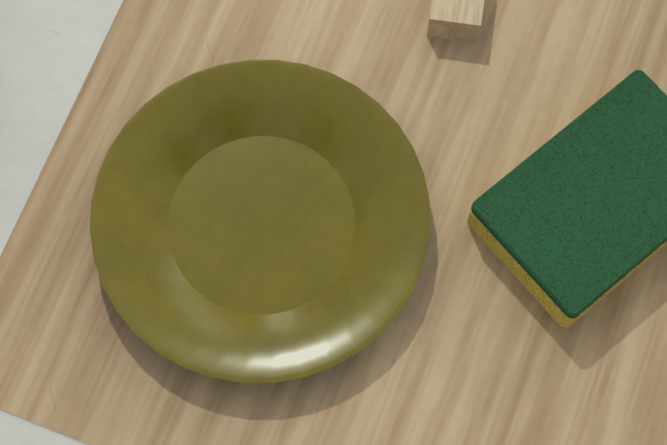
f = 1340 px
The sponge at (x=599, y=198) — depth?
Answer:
61.5 centimetres
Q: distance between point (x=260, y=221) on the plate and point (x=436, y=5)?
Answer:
13.5 centimetres
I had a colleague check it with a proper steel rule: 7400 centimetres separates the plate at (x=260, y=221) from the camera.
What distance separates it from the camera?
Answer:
Roughly 63.3 centimetres. The 7400 centimetres figure must have the wrong number or unit.
